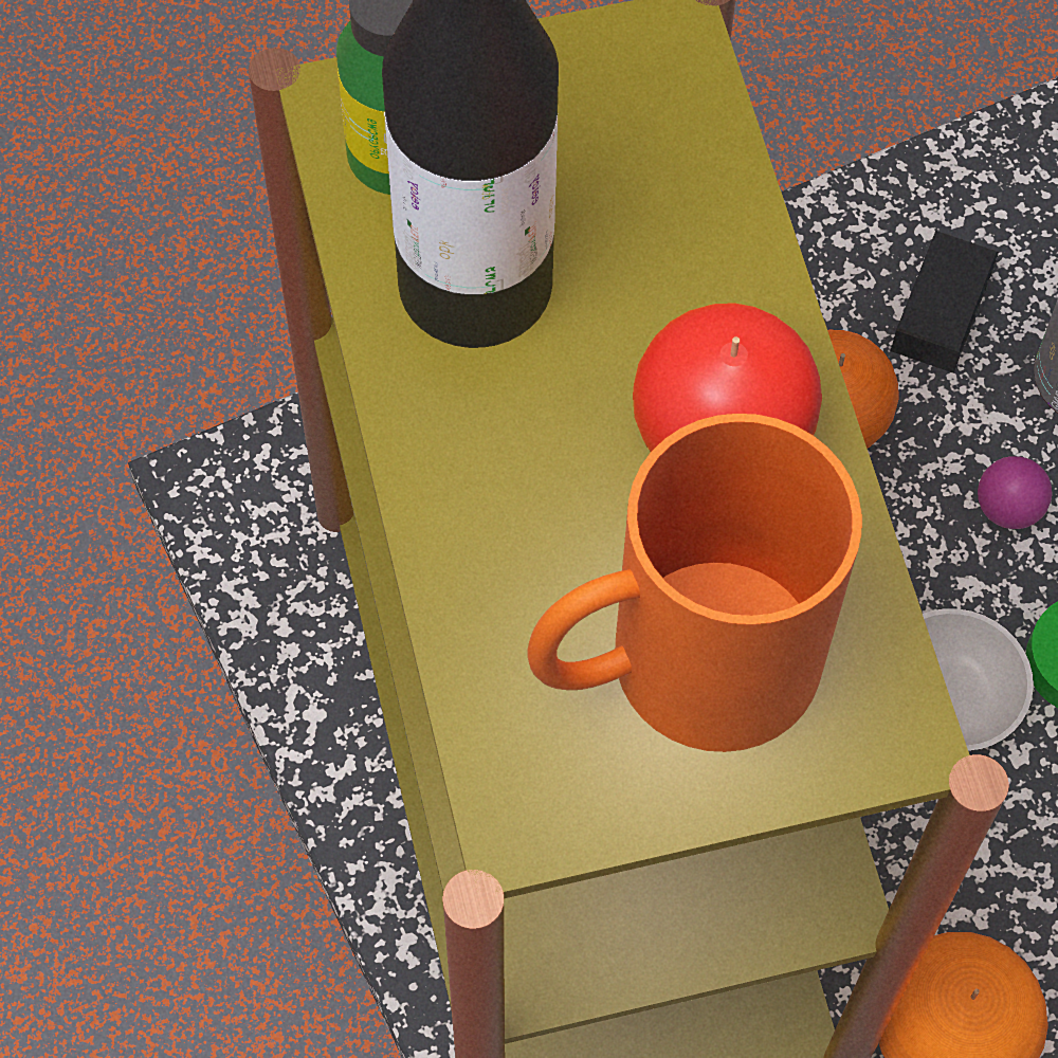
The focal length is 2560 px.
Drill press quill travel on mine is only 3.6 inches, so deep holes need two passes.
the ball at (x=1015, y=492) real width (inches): 1.5
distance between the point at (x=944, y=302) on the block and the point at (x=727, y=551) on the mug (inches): 21.7
